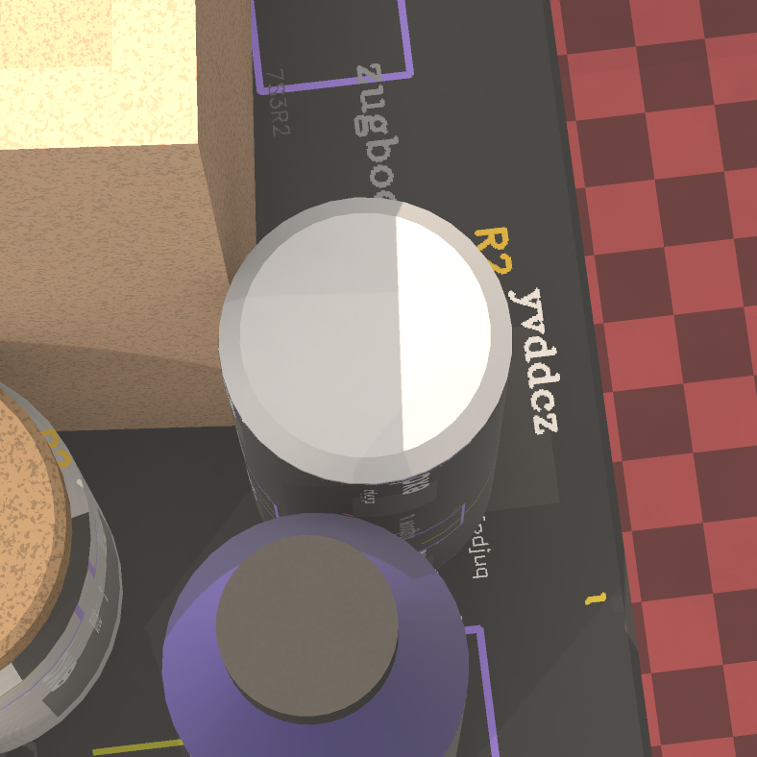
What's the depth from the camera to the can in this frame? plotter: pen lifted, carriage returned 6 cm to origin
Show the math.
Physical size ≈ 5.2 cm
Edges: (219, 354), (504, 398)
Size in pixels = √((504 − 219)² + (398 − 354)²) = 288 px
Focal length ≈ 3210 px
Depth = focal length × physical size / size in pixels = 3210 × 5.2 / 288 = 58.0 cm
